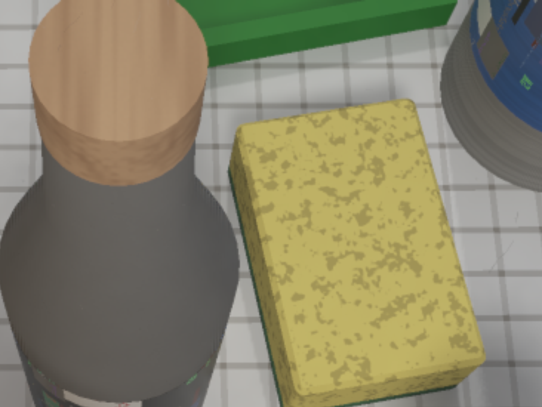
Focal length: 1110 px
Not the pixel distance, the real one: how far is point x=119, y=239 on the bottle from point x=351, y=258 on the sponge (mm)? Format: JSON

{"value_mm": 183}

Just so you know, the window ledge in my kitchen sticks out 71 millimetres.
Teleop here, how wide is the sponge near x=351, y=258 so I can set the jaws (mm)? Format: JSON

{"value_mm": 71}

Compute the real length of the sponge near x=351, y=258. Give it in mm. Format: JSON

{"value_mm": 107}

